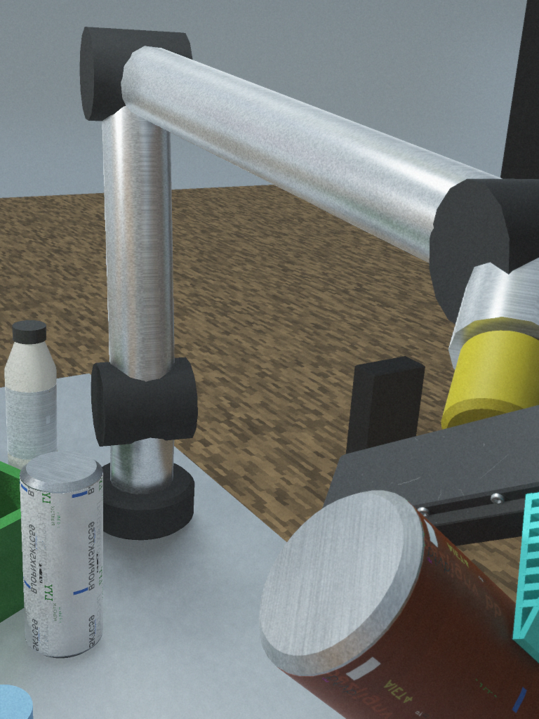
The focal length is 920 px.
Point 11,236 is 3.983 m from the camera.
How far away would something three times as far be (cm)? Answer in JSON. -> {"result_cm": 1194.9}
